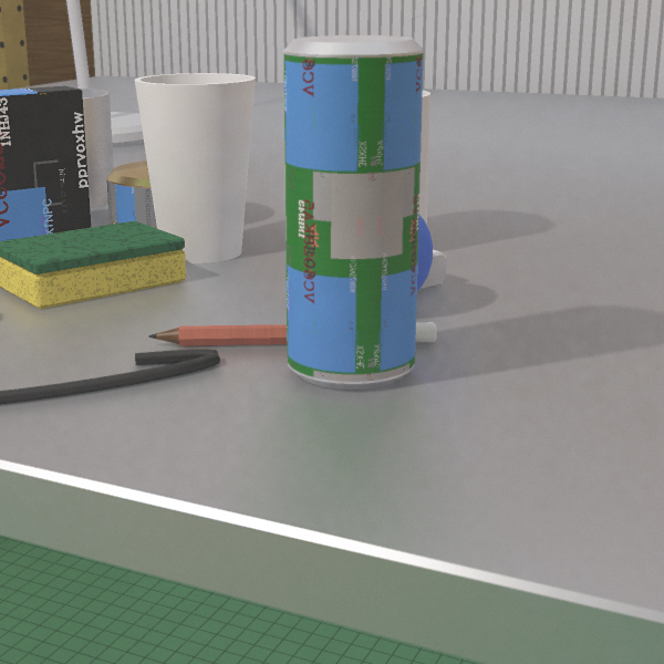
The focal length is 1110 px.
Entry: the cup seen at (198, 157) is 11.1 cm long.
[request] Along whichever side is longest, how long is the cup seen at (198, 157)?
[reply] 11.1 cm
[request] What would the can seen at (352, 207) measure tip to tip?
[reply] approximately 13 cm
